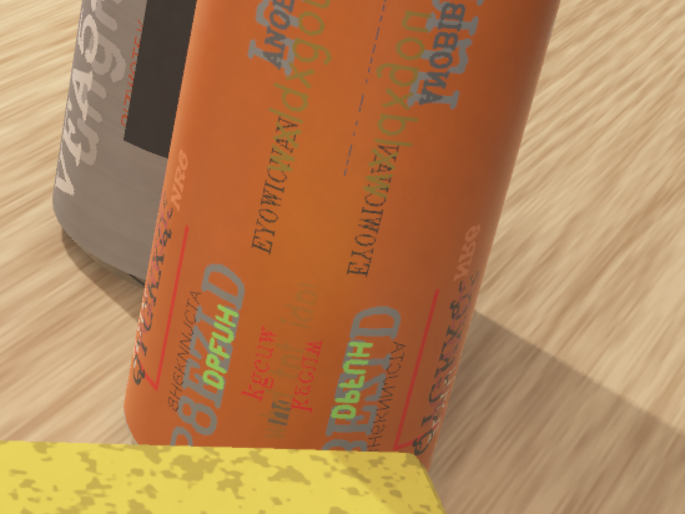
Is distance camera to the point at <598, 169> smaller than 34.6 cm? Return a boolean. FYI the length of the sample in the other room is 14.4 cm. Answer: False
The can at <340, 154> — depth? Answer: Approximately 30.9 cm.
